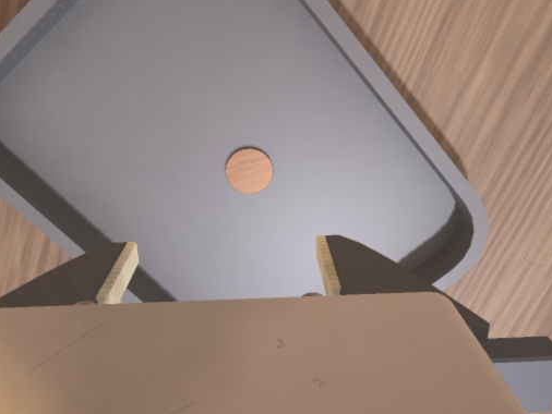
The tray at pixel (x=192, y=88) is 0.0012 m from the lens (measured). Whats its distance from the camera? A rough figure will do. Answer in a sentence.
That 0.0012 m doesn't fit this picture. I'd estimate 0.22 m.
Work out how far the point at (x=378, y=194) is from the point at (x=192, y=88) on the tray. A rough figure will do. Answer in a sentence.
It's about 0.11 m.
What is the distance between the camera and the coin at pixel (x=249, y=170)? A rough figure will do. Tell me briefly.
About 0.23 m.
